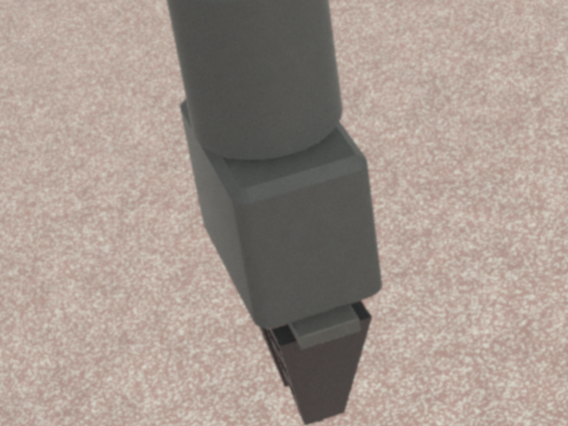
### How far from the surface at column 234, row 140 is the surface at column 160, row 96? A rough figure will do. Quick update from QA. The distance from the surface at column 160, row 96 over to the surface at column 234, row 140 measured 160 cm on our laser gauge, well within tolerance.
160 cm.

